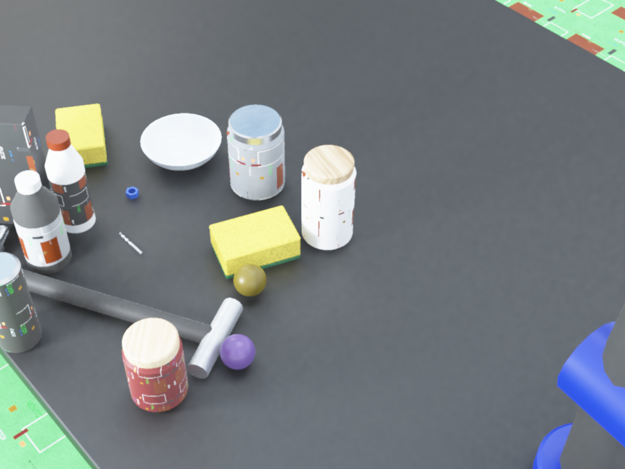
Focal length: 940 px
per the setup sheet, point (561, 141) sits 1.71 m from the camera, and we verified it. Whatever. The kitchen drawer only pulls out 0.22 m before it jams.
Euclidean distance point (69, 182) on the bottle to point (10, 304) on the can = 0.25 m
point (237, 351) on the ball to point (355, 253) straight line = 0.29 m
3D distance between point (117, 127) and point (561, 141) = 0.81 m
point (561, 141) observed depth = 1.71 m
